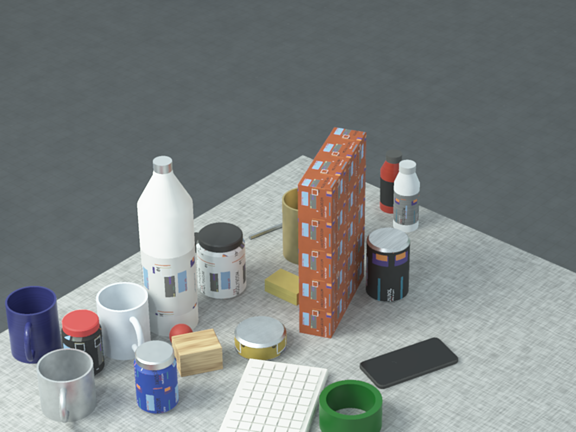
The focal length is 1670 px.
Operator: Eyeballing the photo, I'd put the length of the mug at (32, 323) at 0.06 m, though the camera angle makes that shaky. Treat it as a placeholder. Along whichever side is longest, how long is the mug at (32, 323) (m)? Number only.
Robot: 0.12
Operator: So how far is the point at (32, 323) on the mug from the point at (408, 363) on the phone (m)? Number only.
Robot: 0.6
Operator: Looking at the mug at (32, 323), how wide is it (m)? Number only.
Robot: 0.08
